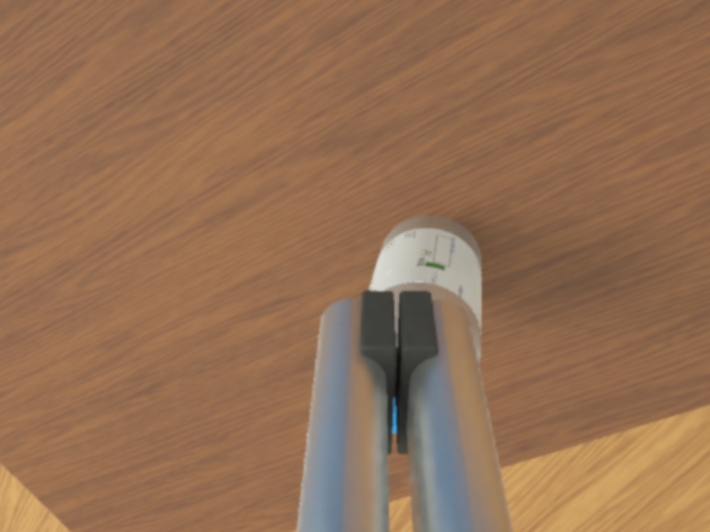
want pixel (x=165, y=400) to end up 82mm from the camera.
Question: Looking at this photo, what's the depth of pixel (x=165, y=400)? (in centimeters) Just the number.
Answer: 40.7

